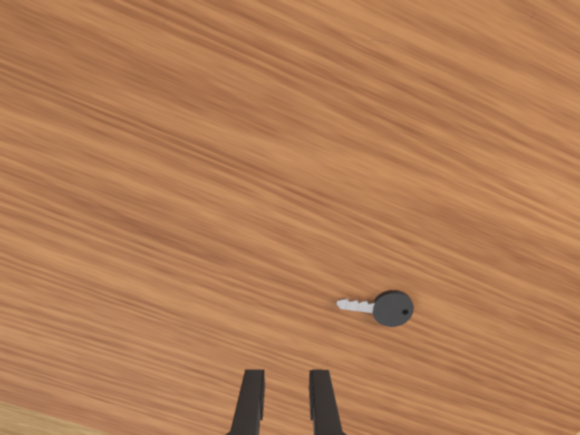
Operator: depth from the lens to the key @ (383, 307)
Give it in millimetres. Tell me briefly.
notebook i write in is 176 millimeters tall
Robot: 221 millimeters from the camera.
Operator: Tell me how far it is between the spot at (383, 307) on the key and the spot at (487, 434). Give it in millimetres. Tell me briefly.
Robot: Roughly 137 millimeters in a straight line.
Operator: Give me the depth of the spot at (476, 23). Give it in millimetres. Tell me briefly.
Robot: It's 166 millimeters away.
